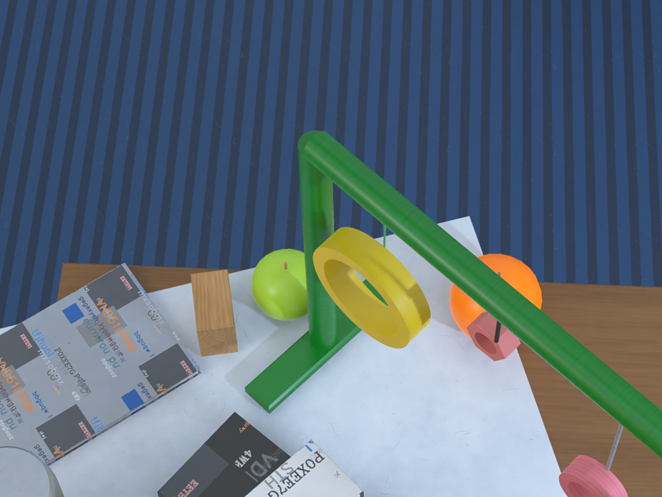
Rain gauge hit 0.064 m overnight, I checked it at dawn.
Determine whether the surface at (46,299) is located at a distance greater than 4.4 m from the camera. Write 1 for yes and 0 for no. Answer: 0
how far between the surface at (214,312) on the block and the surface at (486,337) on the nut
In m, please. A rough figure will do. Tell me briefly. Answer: ~0.3 m
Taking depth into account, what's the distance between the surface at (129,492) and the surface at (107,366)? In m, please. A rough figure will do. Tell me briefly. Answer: It's about 0.1 m.
